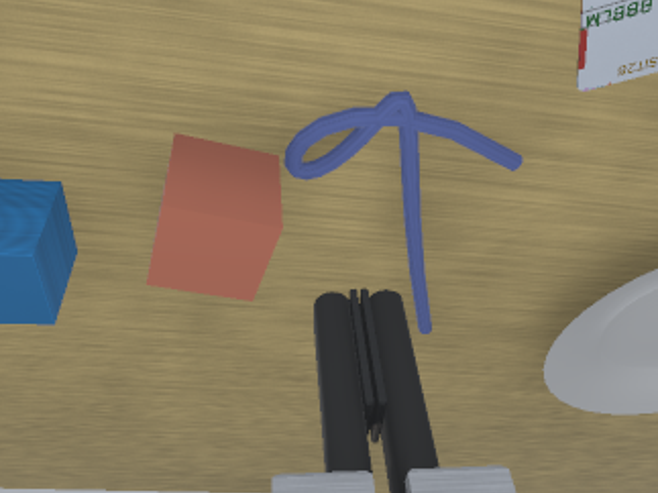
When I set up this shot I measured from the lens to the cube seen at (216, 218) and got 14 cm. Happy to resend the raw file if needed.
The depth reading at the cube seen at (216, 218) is 14 cm.
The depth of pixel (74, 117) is 15 cm.
